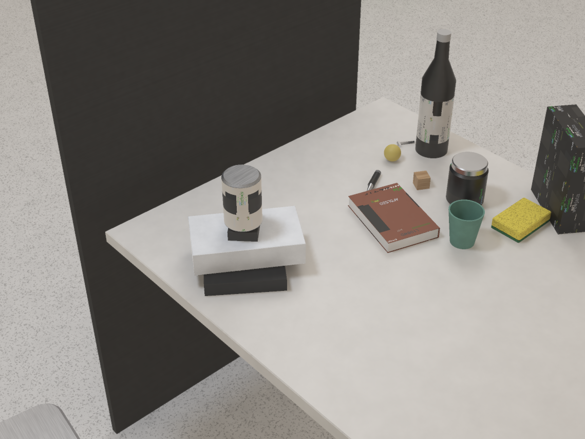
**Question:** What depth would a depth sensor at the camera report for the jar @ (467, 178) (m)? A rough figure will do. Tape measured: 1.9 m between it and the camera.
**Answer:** 1.9 m.

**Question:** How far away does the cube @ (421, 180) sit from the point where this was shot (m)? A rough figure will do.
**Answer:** Roughly 2 m.

